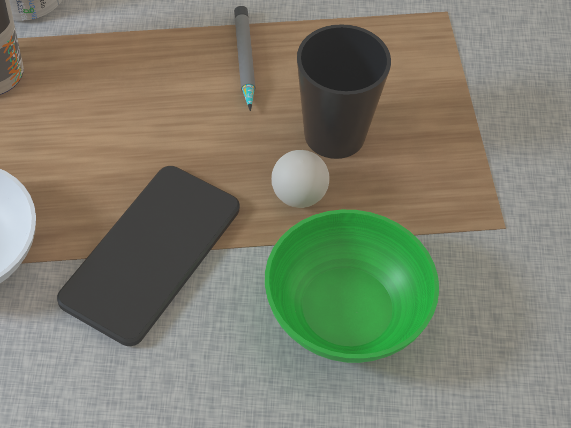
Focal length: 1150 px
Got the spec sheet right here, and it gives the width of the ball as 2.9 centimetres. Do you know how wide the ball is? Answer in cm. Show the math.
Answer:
Actual size ~ 2.9 cm (from the question)
Answer: 2.9 cm
